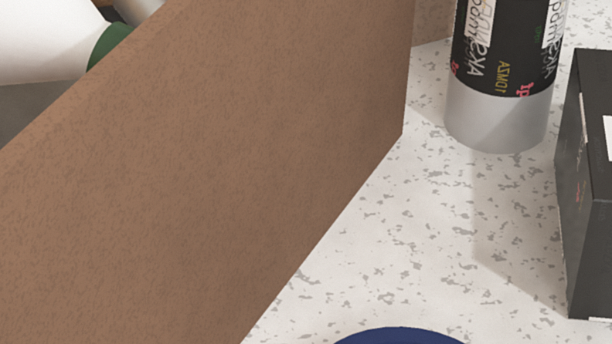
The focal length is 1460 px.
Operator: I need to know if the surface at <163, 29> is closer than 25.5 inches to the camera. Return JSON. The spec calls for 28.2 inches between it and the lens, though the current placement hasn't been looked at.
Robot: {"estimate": true}
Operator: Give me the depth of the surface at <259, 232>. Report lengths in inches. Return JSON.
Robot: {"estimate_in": 27}
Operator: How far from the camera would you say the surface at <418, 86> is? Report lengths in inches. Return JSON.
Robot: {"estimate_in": 34.9}
